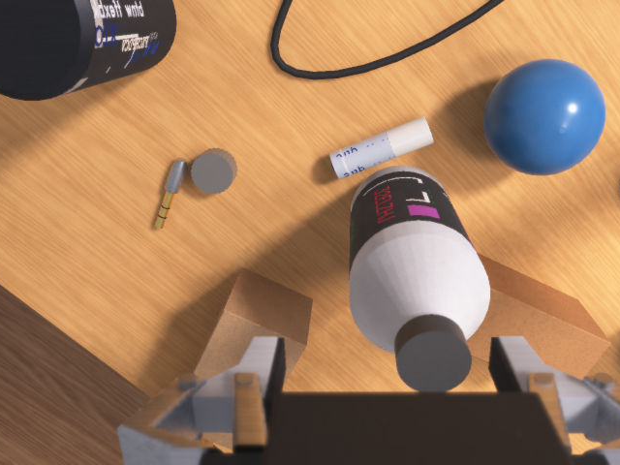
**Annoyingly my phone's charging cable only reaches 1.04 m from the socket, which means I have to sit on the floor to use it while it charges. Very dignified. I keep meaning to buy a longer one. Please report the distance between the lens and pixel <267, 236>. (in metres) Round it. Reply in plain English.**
The depth of pixel <267, 236> is 0.39 m.

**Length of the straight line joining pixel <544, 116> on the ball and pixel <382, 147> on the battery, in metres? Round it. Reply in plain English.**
Pixel <544, 116> on the ball and pixel <382, 147> on the battery are 0.1 m apart.

